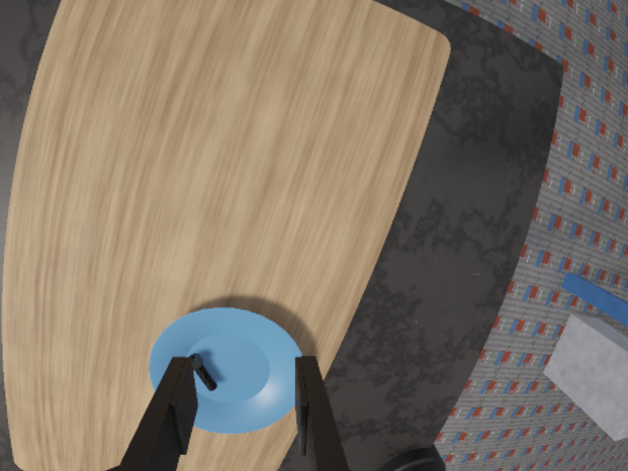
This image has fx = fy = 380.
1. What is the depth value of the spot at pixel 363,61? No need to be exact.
around 29 cm
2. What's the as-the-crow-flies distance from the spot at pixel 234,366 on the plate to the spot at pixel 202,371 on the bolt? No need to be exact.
around 3 cm
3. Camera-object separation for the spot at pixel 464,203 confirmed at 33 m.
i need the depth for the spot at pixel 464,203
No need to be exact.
That 33 m doesn't fit this picture. I'd estimate 33 cm.
